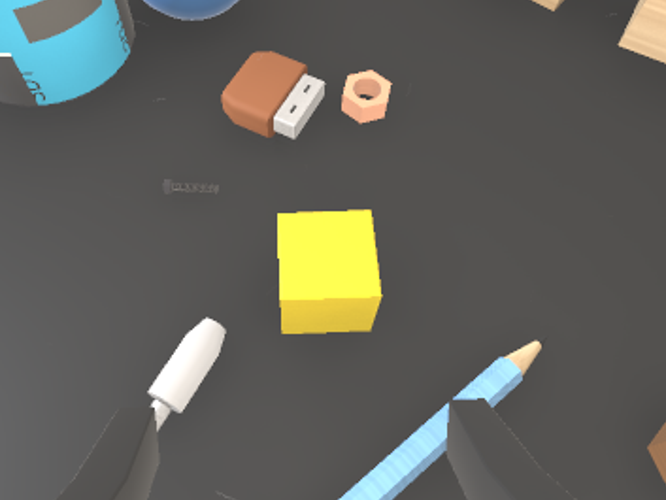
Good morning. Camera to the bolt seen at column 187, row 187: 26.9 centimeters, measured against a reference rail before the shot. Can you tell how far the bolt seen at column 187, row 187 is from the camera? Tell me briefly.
No need to estimate: it's 26.9 centimeters.

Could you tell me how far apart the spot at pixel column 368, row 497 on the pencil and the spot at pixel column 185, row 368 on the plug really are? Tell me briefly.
8 centimeters

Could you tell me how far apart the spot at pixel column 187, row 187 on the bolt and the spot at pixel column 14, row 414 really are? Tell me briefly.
Straight line: 11.8 centimeters.

